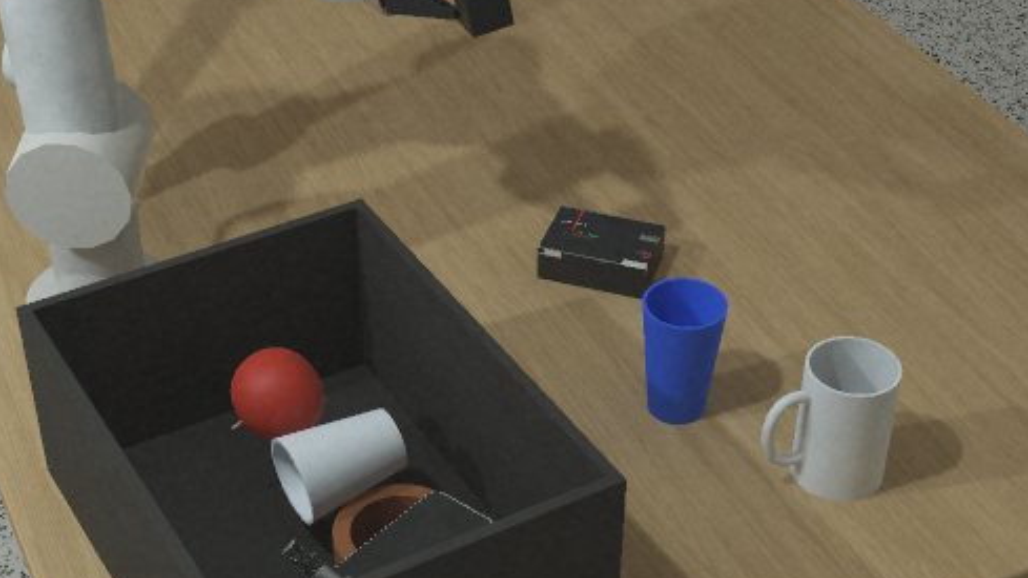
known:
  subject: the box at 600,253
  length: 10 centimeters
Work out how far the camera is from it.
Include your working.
Real size ≈ 10.0 cm (as stated)
Edge pixels: (544, 240), (659, 264)
Size in the image = sqrt((659 - 544)^2 + (264 - 240)^2) = 117 px
Focal length ≈ 1860 px
Distance from the camera = focal length * real size / size in the image = 1860 * 10.0 / 117 = 159.0 cm
